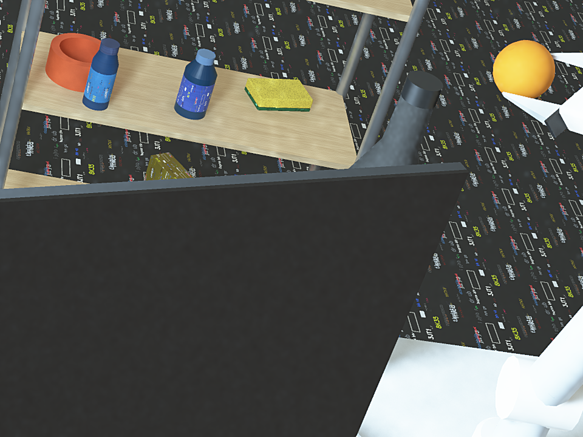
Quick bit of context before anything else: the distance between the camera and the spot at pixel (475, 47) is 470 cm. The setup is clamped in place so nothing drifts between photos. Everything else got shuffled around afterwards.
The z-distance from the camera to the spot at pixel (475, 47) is 470 cm.
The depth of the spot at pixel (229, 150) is 382.4 cm.
